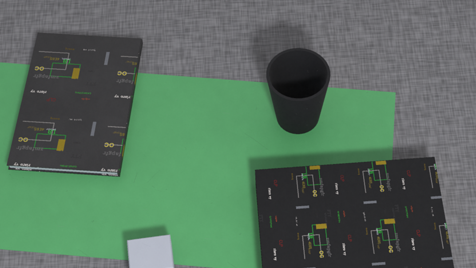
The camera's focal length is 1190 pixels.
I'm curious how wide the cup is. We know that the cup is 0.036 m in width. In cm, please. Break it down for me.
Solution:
Real size ≈ 3.6 cm, as given
So the width is 3.6 cm.
